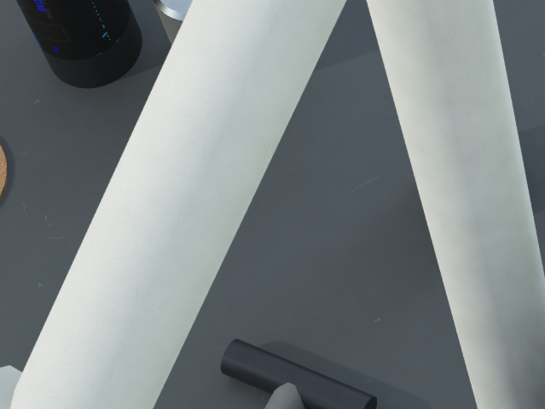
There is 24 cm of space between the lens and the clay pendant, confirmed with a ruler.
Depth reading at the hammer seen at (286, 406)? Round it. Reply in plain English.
Maybe 152 cm.
